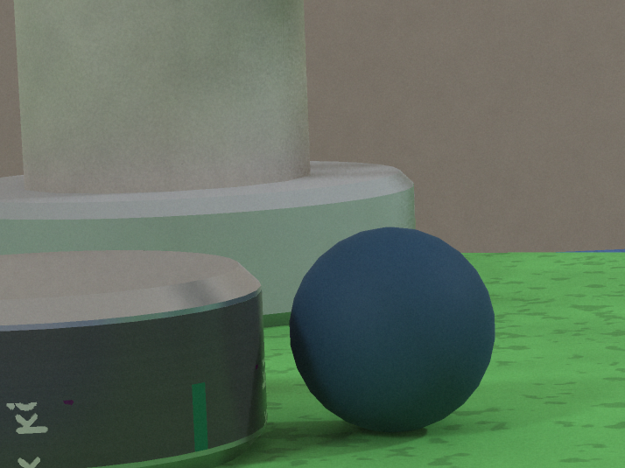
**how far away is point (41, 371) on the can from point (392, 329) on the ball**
7 cm

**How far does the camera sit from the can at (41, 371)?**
41 cm

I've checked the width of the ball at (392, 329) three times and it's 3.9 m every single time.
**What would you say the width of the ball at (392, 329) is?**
That 3.9 m doesn't fit this picture. I'd estimate 3.9 cm.

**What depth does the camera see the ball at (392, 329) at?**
43.8 cm

